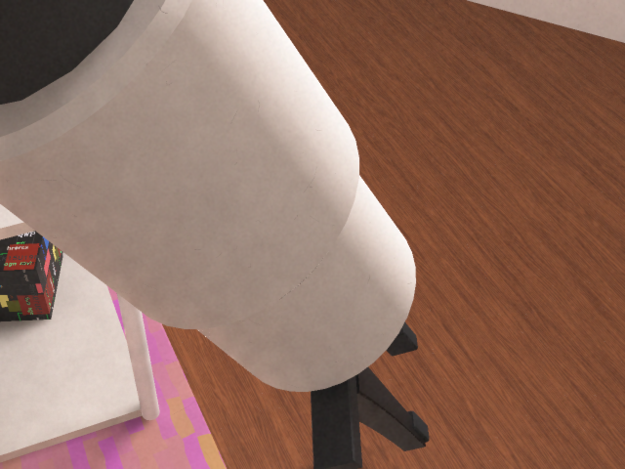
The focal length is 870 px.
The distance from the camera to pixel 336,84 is 2.801 m.
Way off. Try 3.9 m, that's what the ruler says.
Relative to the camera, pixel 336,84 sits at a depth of 3.9 m.
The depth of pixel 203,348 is 2.794 m.
